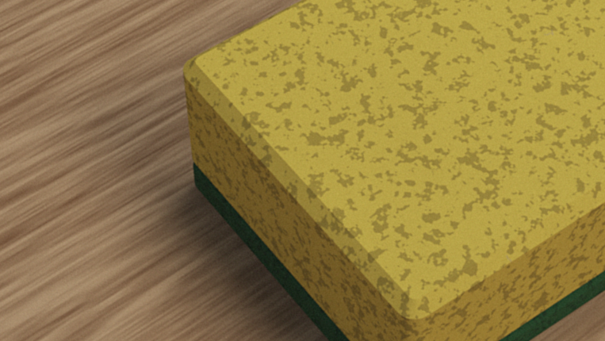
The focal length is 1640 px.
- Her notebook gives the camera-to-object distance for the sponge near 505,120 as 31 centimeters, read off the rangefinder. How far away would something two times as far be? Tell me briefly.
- It works out to 62 centimeters.
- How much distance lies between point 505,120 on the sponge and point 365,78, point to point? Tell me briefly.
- Between point 505,120 on the sponge and point 365,78, the distance is 2.9 centimeters.
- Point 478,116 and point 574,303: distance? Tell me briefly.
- The straight-line distance between point 478,116 and point 574,303 is 4.5 centimeters.
